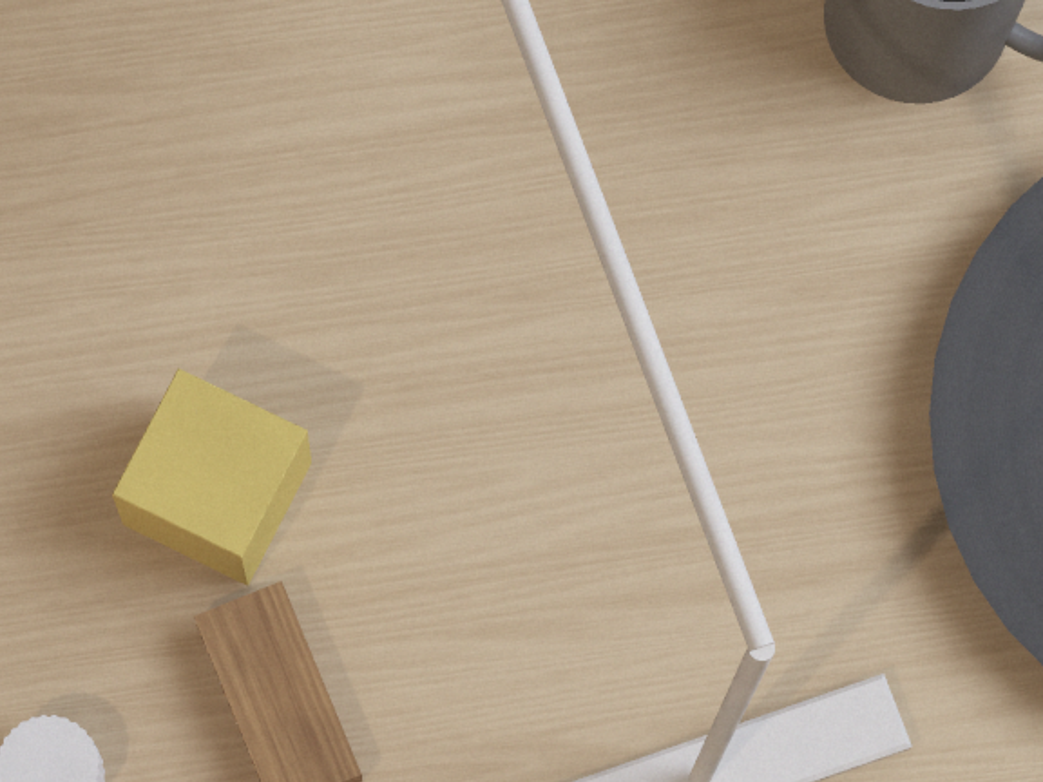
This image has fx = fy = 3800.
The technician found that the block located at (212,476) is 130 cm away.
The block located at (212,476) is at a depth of 130 cm.
